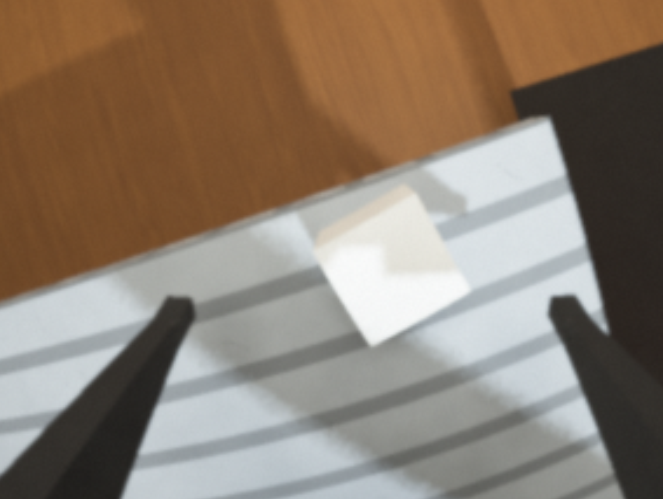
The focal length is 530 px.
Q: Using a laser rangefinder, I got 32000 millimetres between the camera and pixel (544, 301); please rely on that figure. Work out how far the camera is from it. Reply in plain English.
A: Roughly 223 millimetres. The 32000 millimetres figure must have the wrong number or unit.
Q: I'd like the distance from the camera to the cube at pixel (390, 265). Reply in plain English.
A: 181 millimetres.
